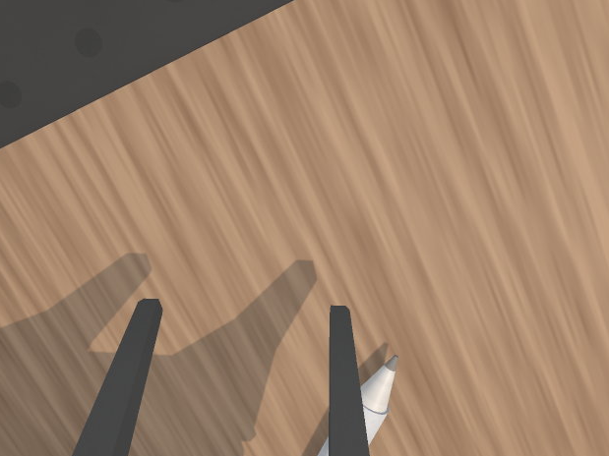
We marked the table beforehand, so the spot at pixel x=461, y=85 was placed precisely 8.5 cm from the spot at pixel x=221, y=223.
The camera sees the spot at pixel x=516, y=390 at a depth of 16.8 cm.
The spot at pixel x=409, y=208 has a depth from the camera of 15.2 cm.
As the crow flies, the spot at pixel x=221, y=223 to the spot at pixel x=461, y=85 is 8.5 cm.
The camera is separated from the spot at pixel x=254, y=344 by 16.7 cm.
